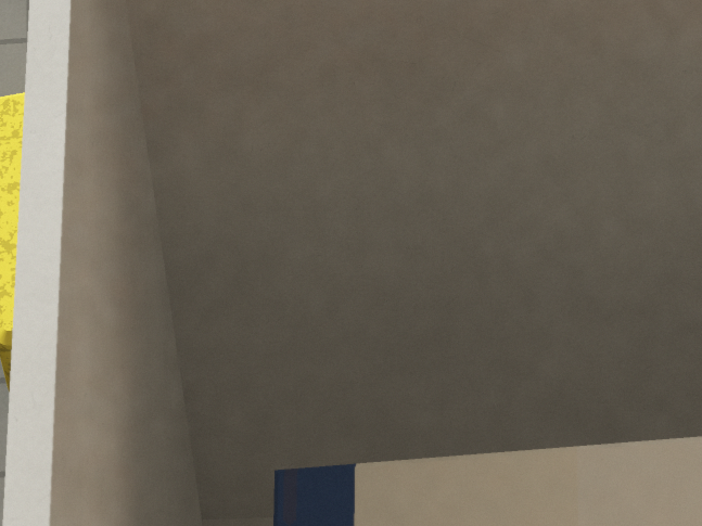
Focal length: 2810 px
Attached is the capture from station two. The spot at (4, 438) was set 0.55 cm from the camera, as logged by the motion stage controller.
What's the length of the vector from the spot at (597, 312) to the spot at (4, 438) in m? 0.134 meters
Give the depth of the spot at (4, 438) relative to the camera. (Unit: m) That 0.55 cm doesn't fit this picture. I'd estimate 0.554 meters.
